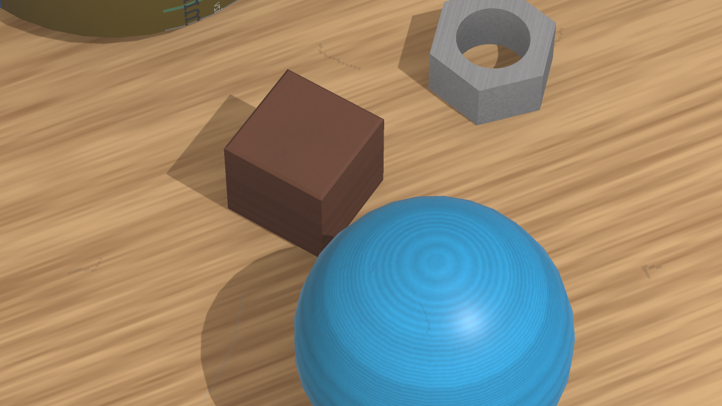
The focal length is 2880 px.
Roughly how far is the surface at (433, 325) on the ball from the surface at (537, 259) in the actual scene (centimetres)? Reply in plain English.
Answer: The direct distance between the surface at (433, 325) on the ball and the surface at (537, 259) works out to 2.9 cm.
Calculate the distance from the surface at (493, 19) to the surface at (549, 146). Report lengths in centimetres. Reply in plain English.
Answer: A string stretched from the surface at (493, 19) to the surface at (549, 146) would measure 3.2 cm.
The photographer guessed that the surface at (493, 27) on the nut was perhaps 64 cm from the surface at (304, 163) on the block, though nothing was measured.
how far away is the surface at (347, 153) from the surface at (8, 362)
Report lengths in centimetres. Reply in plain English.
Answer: Going straight from the surface at (8, 362) to the surface at (347, 153) covers 8.5 cm.
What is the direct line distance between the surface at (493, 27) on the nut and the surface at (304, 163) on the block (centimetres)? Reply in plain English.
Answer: In the real scene, the surface at (493, 27) on the nut and the surface at (304, 163) on the block are separated by 6.7 cm, point to point.
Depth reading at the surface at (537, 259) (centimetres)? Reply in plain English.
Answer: The surface at (537, 259) is at a depth of 57 cm.
